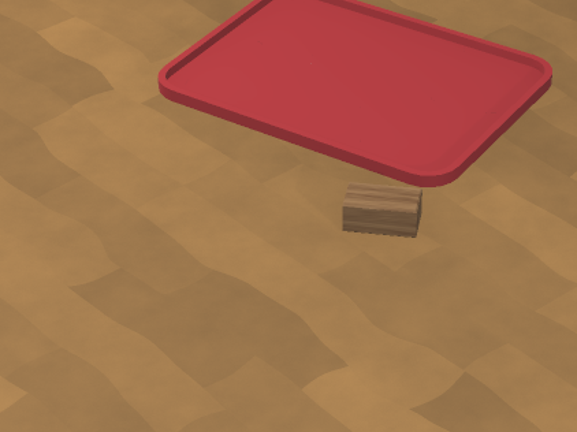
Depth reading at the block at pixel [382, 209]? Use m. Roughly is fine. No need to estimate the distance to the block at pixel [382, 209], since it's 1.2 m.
1.2 m.
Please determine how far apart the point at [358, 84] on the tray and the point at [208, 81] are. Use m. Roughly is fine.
Roughly 0.1 m.
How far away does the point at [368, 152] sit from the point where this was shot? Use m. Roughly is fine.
Roughly 1.3 m.
